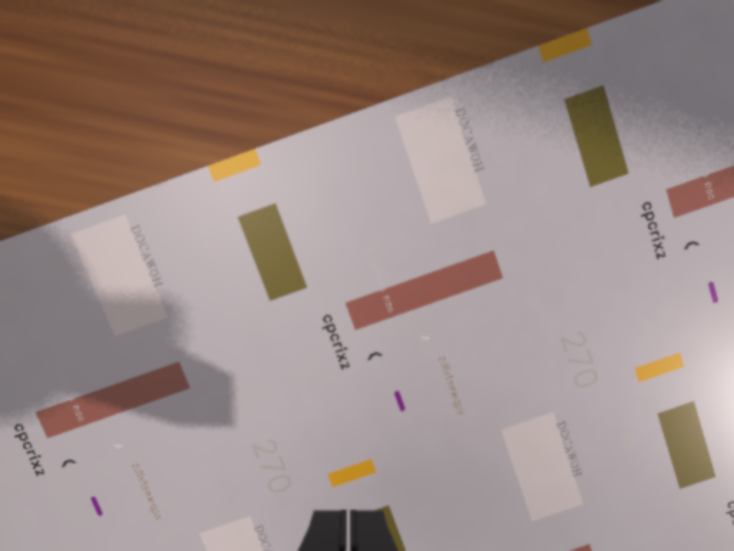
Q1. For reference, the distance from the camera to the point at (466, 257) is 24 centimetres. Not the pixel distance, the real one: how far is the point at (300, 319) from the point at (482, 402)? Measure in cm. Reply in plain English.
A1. The vector from the point at (300, 319) to the point at (482, 402) has a length of 8.1 centimetres.

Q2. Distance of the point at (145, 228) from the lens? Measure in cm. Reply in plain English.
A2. The depth of the point at (145, 228) is 23.6 centimetres.

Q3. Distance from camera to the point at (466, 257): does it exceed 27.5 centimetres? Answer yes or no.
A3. No.

